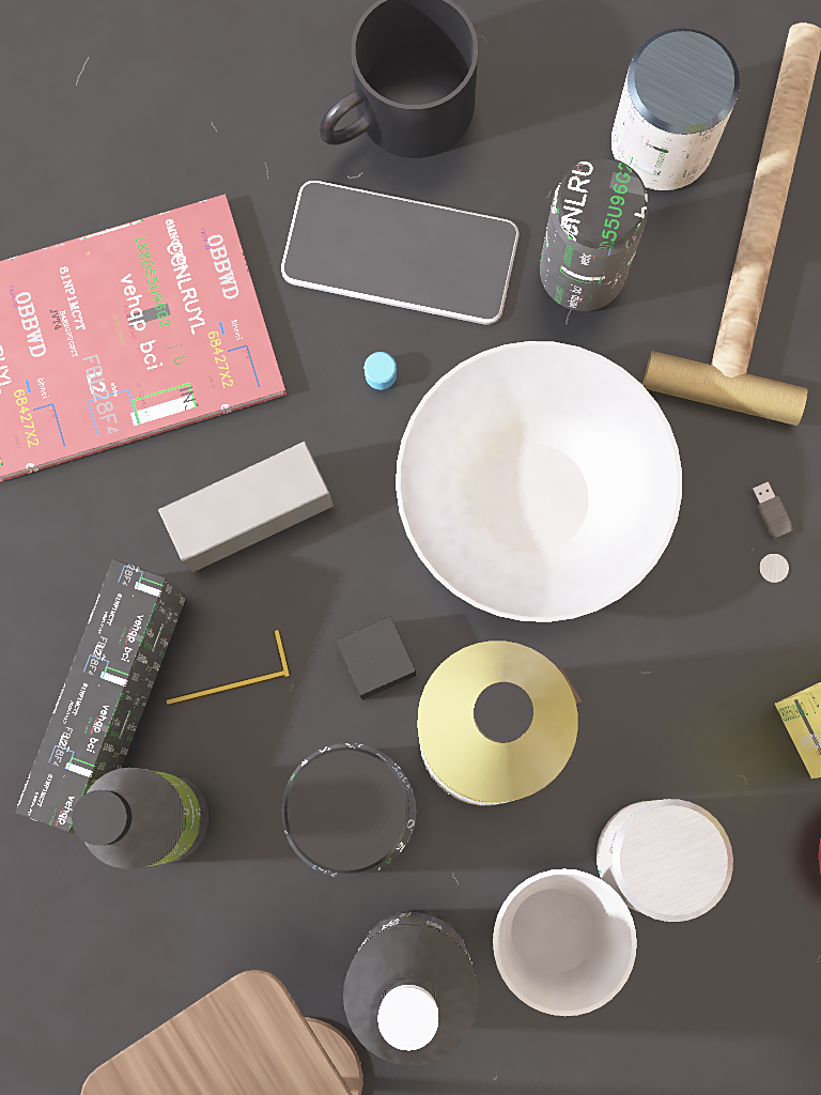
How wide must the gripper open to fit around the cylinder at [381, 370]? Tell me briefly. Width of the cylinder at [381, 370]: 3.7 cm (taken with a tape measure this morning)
3.7 cm wide.
